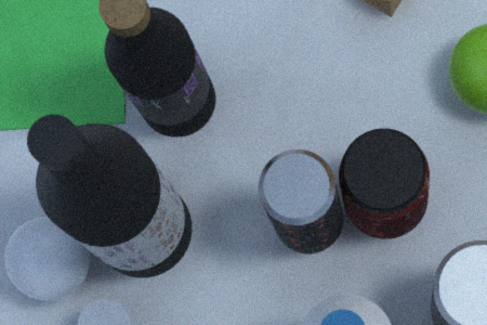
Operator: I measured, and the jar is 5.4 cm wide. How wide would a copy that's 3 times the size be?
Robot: That would be 16.2 cm.
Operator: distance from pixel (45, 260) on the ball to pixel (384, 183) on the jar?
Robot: 21.5 cm
